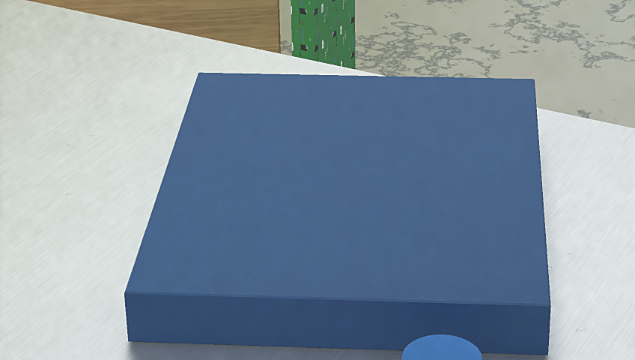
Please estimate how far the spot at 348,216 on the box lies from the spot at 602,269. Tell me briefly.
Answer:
Roughly 133 mm in a straight line.
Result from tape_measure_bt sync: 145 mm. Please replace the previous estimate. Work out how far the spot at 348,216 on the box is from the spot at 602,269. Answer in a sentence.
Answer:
The stated value is 145 mm.
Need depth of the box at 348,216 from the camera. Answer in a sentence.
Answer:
The depth is 940 mm.
